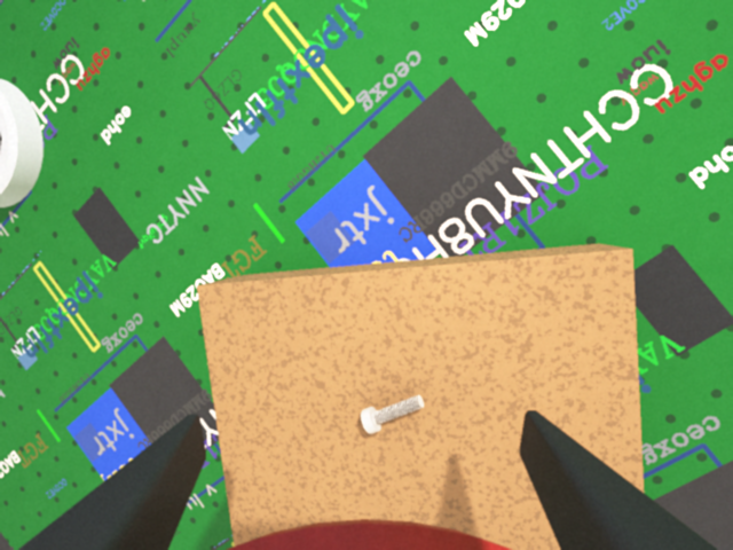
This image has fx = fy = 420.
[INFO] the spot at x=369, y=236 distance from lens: 24 centimeters
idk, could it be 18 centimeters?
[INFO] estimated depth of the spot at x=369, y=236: 24 centimeters
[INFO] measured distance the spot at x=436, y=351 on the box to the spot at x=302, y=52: 18 centimeters
